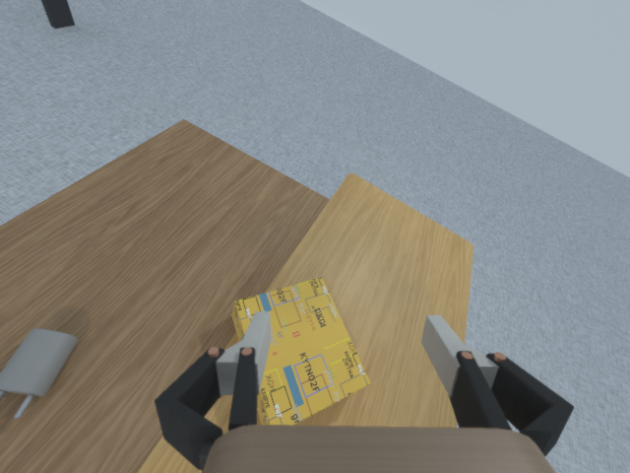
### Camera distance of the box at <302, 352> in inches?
10 inches

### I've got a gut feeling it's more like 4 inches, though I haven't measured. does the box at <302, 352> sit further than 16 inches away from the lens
no

